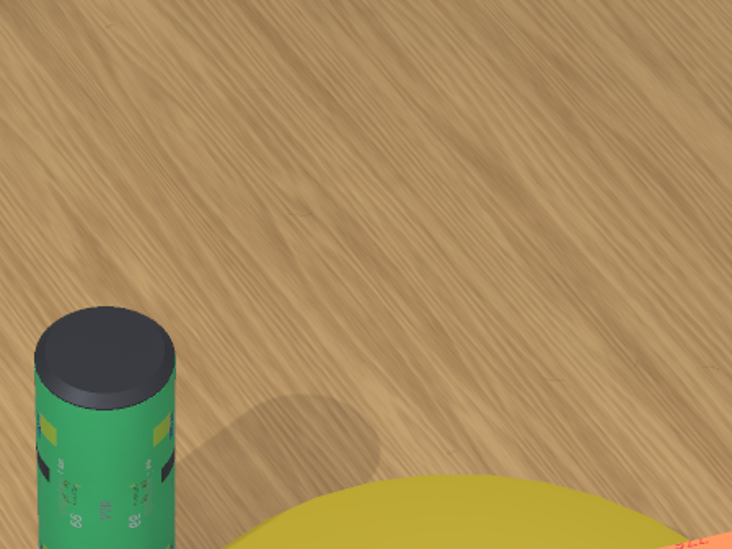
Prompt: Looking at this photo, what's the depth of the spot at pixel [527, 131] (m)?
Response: 2.18 m, roughly.

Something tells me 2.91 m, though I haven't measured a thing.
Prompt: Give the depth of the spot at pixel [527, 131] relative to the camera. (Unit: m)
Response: It's 2.18 m away.

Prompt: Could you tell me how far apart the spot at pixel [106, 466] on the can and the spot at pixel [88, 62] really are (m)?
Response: Just about 0.34 m.

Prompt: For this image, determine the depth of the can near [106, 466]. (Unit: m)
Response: 1.9 m, roughly.

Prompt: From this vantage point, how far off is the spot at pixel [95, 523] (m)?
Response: It's 1.93 m away.

